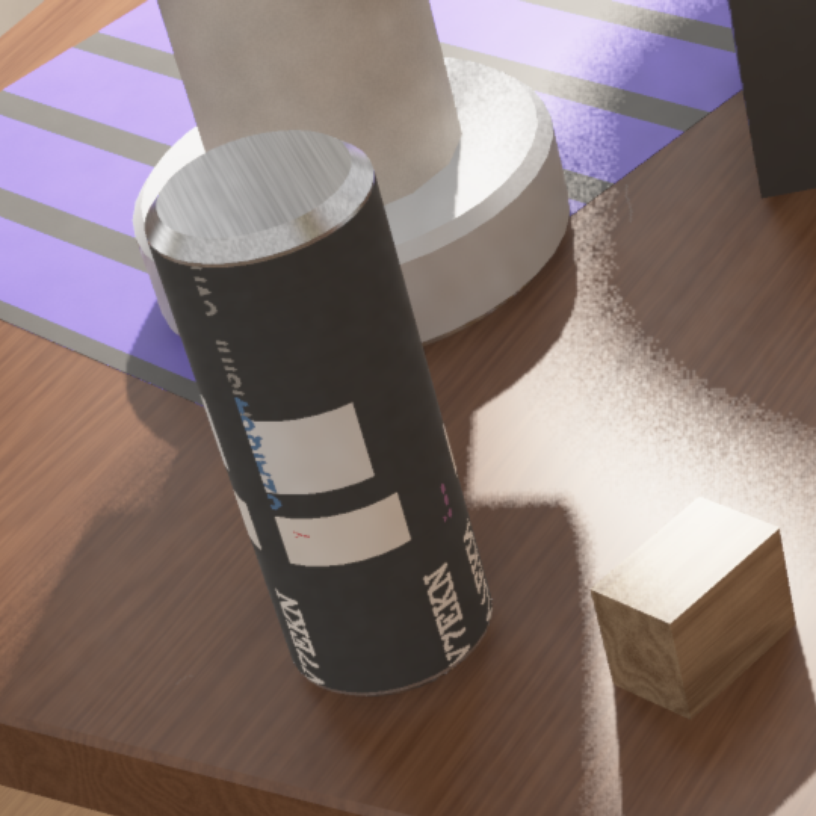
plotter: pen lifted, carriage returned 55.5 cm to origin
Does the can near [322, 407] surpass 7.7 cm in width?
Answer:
No.
